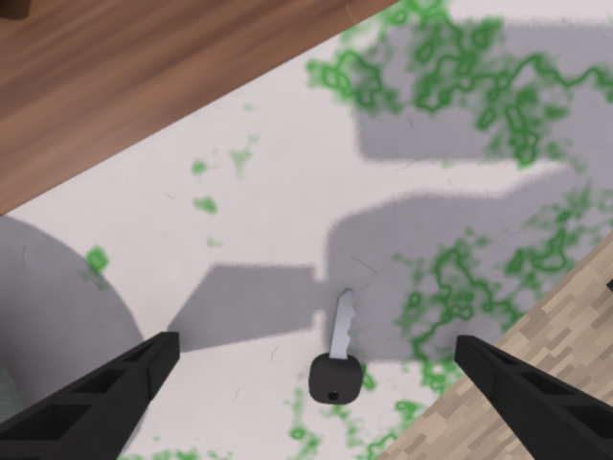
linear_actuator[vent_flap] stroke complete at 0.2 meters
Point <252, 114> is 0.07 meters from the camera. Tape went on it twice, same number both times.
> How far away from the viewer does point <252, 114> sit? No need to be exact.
0.07 meters.
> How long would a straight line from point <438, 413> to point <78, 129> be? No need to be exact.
1.13 meters
